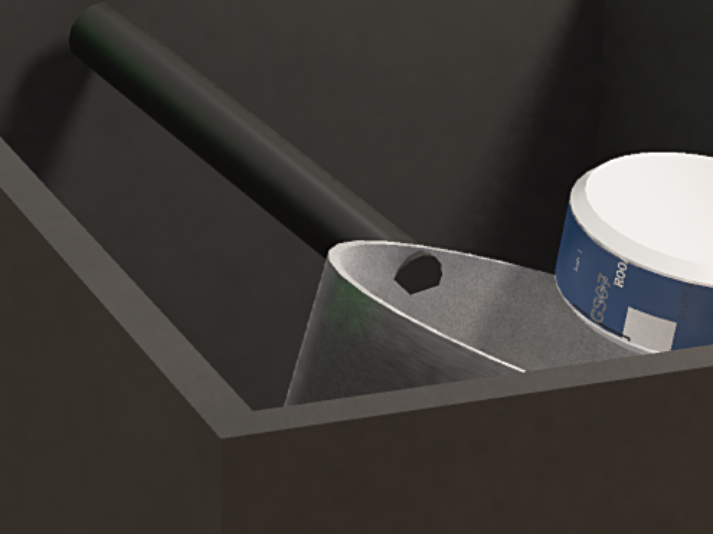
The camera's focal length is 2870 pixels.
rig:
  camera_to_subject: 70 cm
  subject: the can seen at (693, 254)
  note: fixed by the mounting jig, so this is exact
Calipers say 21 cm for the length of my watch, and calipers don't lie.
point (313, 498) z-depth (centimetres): 51
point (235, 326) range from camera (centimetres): 86
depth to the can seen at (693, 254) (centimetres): 70
